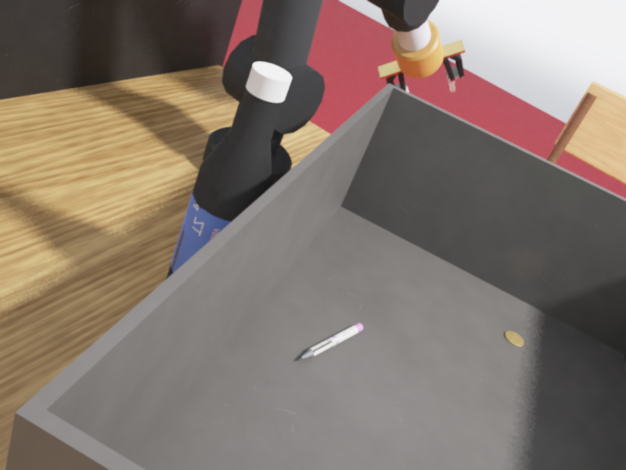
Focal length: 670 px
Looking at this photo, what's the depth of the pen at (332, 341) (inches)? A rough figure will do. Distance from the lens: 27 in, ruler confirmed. 27
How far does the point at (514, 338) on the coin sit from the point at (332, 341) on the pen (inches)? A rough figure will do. 10
